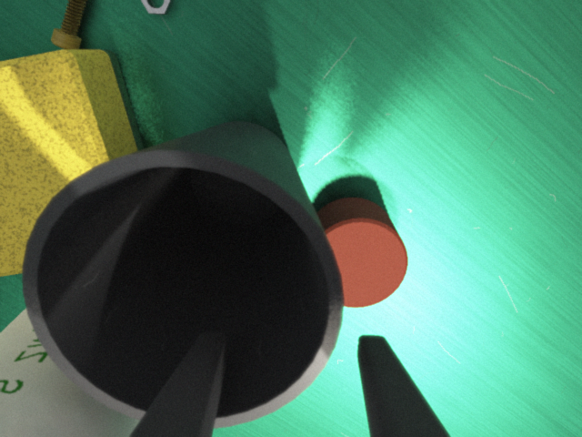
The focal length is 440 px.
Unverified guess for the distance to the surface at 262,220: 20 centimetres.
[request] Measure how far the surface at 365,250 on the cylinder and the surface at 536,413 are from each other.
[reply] Roughly 14.9 centimetres in a straight line.
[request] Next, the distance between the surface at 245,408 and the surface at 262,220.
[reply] approx 9.5 centimetres
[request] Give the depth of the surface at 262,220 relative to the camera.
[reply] Around 18.7 centimetres.
